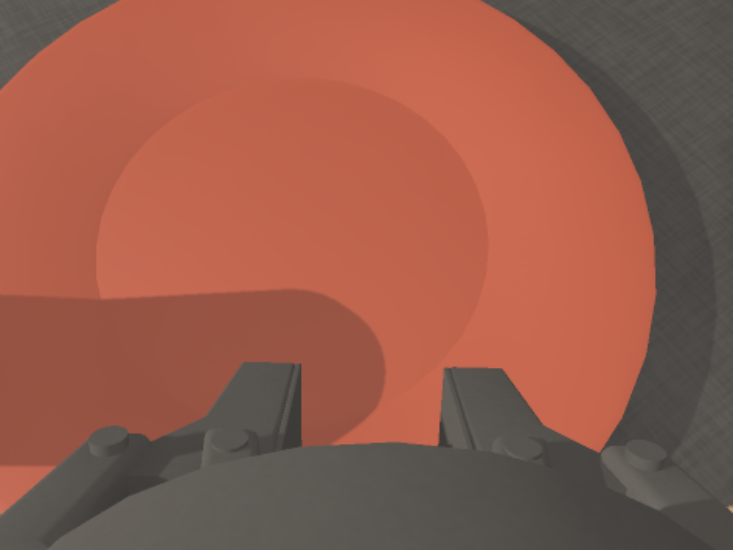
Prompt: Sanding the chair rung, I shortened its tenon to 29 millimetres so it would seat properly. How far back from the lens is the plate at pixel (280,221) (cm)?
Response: 22.3

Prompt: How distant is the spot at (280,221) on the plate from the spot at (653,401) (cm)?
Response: 14.4

